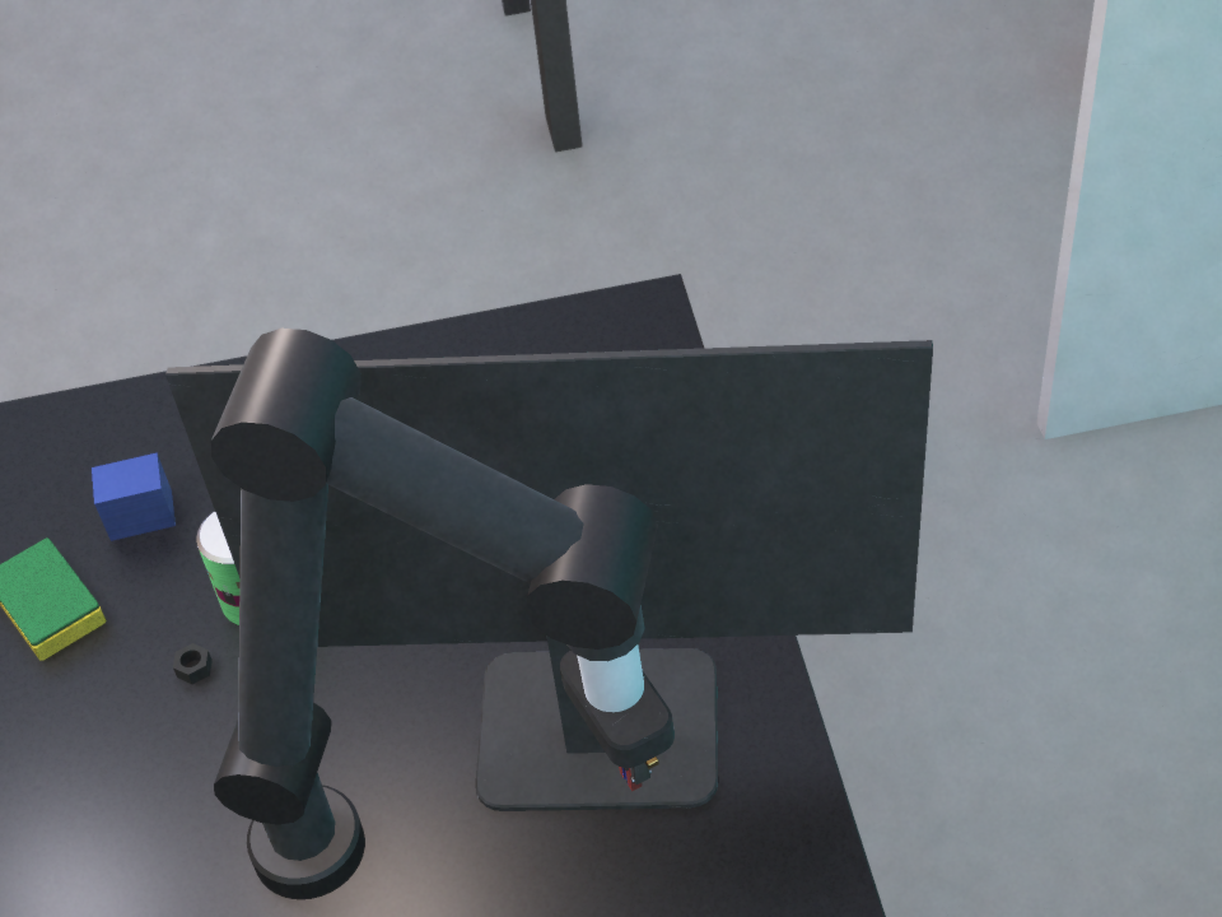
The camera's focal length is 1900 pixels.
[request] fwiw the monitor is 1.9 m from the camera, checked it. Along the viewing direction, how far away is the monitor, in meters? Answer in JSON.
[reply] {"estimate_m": 1.9}
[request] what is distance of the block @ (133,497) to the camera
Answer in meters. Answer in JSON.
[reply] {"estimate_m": 2.45}
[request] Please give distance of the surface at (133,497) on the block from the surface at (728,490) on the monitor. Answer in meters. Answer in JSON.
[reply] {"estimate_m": 0.92}
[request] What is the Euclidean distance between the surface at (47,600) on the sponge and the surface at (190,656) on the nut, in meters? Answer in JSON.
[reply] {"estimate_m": 0.2}
